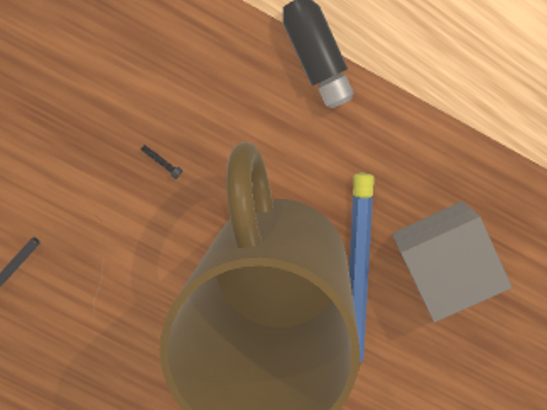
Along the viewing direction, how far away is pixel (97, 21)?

312 millimeters.

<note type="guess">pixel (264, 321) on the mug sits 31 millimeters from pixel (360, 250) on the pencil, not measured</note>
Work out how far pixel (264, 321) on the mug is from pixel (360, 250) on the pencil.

66 millimeters.

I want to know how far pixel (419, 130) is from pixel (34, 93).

199 millimeters.

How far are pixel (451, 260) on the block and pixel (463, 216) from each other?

23 millimeters.

